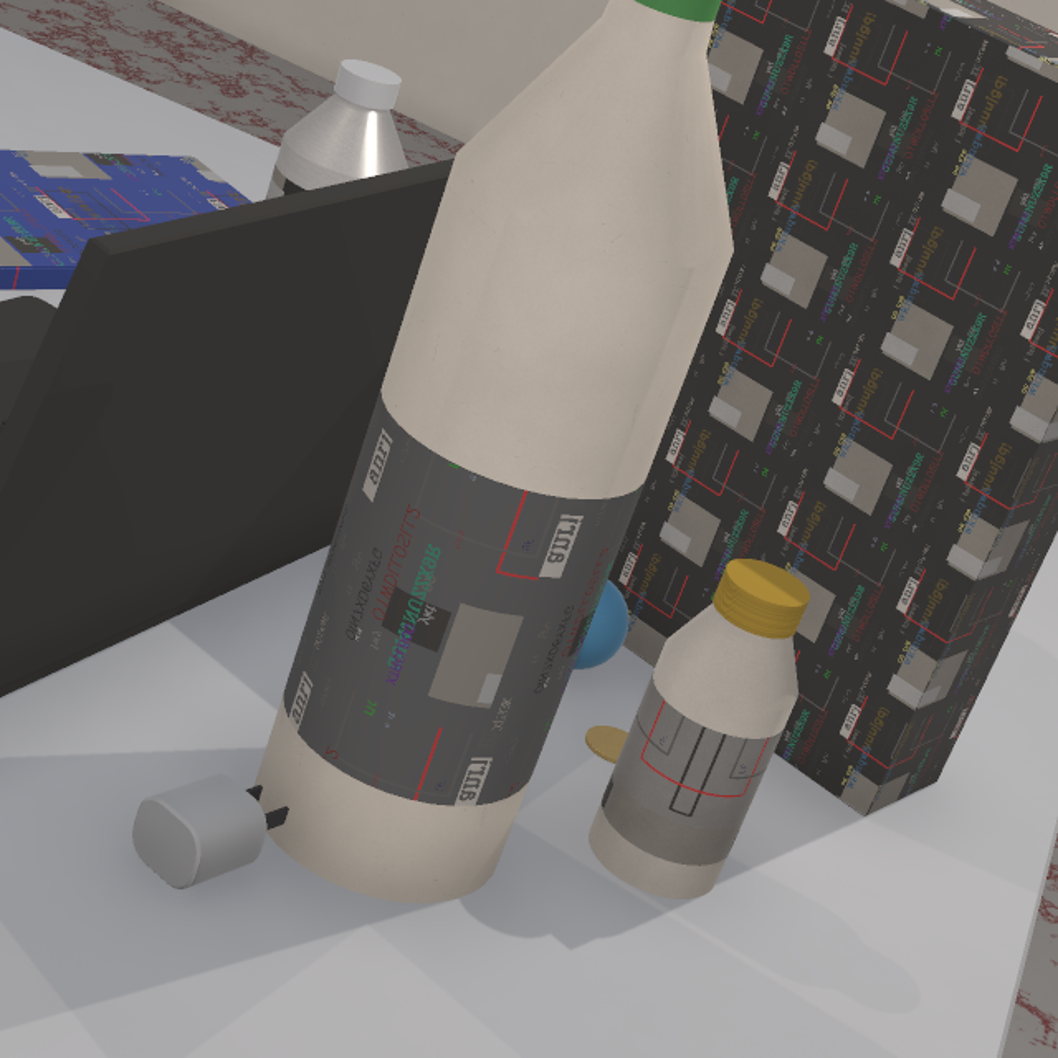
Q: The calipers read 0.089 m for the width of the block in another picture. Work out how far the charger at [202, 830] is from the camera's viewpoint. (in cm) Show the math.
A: Real span: about 4.1 cm
Edge pixels: (137, 854), (260, 806)
Apparent span = sqrt((260 - 137)^2 + (854 - 806)^2) = 132 px
Focal length: about 2250 px
Distance from the camera = focal length * real span / apparent span = 2250 * 4.1 / 132 = 69.9 cm
